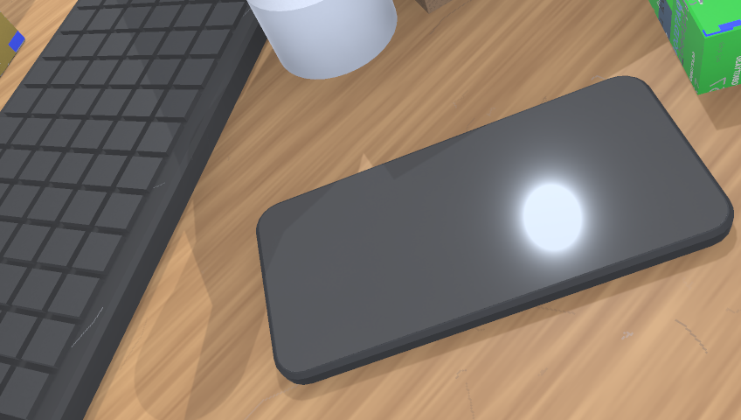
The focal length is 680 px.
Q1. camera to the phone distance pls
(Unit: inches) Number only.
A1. 9

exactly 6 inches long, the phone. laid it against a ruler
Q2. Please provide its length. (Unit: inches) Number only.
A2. 6

